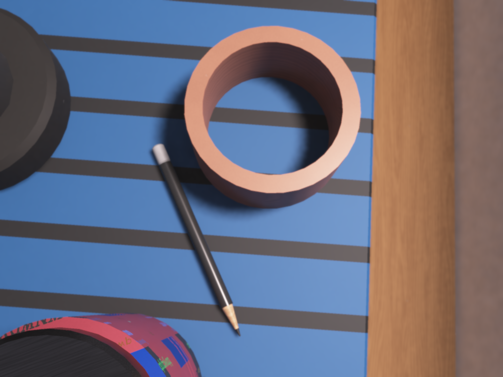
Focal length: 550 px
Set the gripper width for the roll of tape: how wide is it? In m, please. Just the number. 0.095
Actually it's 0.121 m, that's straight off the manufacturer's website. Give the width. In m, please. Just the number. 0.121
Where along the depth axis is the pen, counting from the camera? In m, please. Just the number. 0.412
